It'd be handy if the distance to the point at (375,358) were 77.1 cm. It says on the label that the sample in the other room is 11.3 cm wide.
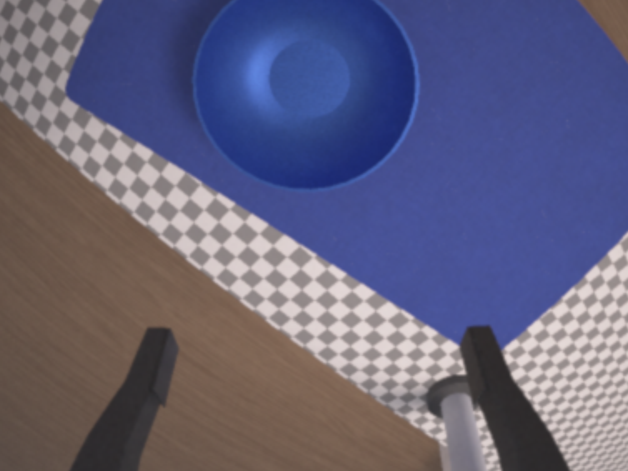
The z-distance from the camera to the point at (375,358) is 55.8 cm.
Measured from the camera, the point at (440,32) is 35.9 cm away.
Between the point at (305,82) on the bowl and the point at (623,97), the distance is 35.9 cm.
